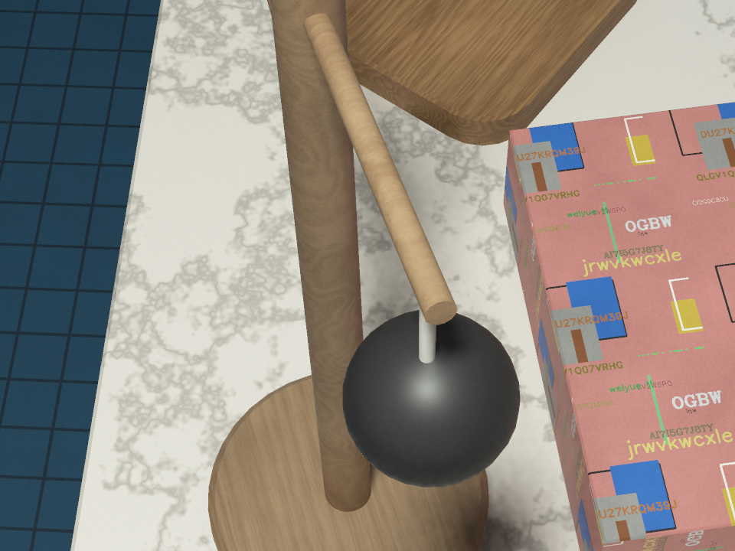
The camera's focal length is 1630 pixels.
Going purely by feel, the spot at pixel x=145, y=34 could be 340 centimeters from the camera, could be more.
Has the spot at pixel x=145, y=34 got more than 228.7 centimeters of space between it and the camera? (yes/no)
no

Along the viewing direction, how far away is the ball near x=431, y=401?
approx. 34.6 centimeters

